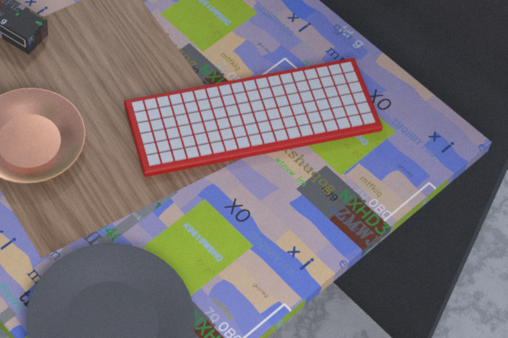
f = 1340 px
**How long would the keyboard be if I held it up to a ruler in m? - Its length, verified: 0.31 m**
0.31

